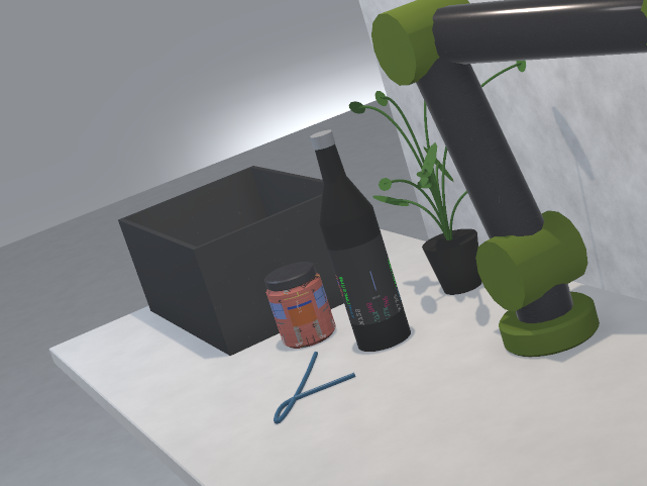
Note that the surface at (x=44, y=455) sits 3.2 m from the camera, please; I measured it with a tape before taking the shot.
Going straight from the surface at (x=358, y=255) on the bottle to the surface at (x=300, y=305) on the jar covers 0.14 m.
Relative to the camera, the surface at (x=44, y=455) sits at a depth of 3.2 m.
